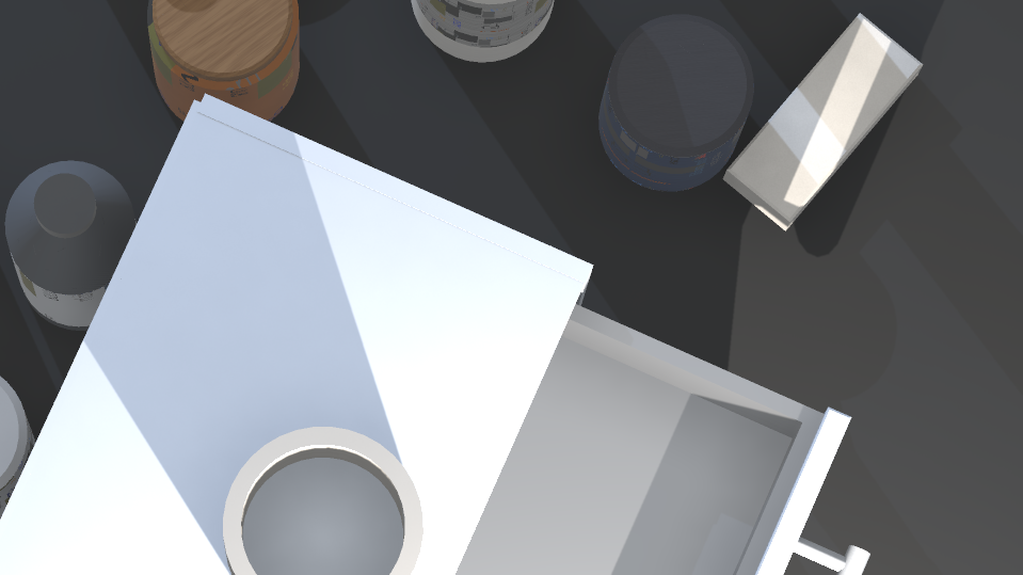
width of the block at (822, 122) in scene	0.04 m
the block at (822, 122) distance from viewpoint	2.96 m
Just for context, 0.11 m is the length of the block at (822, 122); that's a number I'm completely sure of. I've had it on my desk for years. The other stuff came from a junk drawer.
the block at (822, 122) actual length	0.11 m
